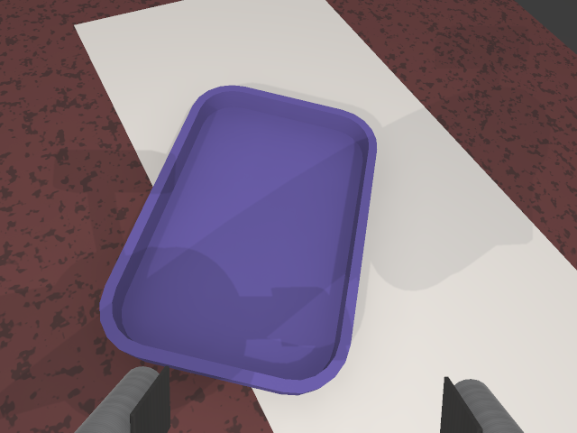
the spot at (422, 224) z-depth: 246 mm.
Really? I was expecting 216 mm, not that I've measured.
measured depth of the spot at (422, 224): 246 mm.
